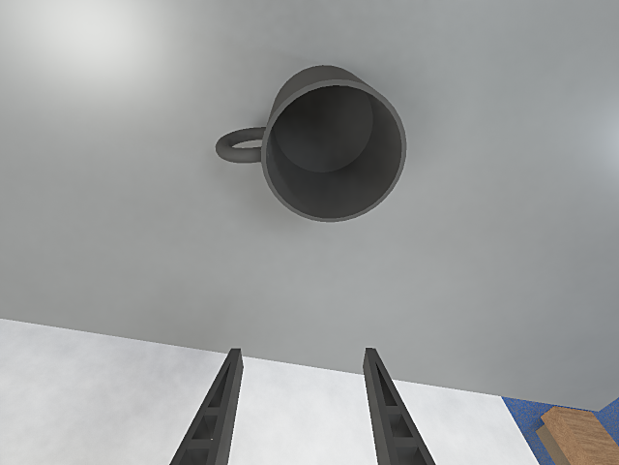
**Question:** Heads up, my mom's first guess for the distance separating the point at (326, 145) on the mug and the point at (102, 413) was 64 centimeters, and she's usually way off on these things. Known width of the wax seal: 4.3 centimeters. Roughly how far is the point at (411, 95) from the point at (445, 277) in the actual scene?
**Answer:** 21.7 centimeters

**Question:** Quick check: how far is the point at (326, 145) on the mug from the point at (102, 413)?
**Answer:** 54 centimeters

